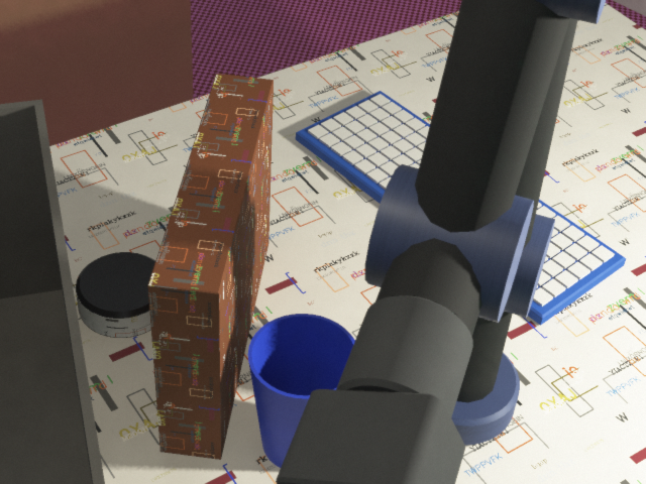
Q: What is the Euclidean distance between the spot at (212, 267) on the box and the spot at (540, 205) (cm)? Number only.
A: 47.2
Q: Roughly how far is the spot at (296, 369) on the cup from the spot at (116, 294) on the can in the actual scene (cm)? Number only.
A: 19.3
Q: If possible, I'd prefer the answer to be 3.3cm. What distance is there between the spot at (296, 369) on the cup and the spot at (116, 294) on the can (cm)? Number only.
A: 19.3
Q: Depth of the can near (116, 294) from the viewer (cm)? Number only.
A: 103
